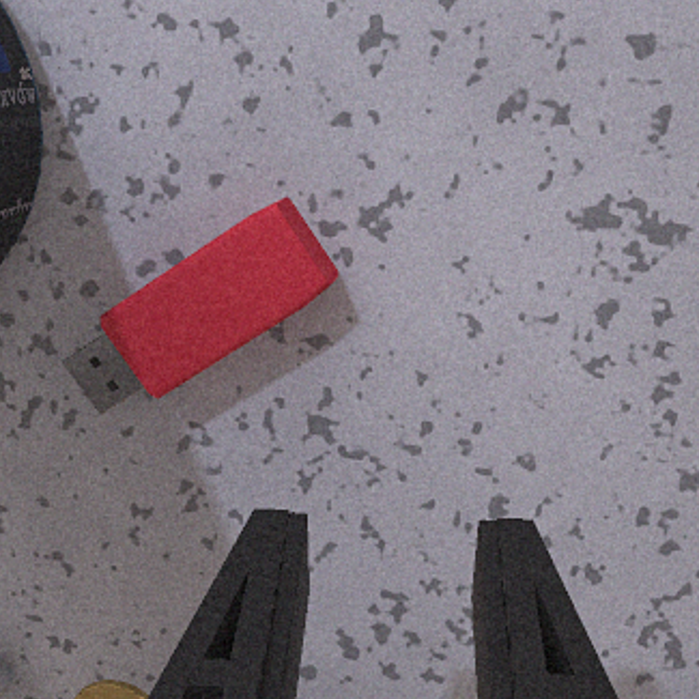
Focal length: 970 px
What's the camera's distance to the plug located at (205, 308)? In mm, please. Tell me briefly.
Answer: 165 millimeters or so.
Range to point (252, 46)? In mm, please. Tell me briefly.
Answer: Roughly 161 millimeters from the viewpoint.
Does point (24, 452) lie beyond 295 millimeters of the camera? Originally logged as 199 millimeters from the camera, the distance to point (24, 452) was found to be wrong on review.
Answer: no
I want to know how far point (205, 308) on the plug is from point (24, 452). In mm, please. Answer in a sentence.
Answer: That's roughly 54 millimeters.
